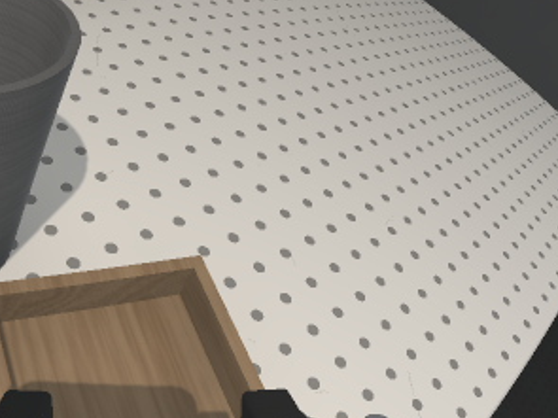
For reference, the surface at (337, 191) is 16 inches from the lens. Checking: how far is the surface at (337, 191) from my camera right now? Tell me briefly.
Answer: The stated value is 16 inches.
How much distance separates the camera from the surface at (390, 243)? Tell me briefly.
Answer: 15.5 inches from the camera.
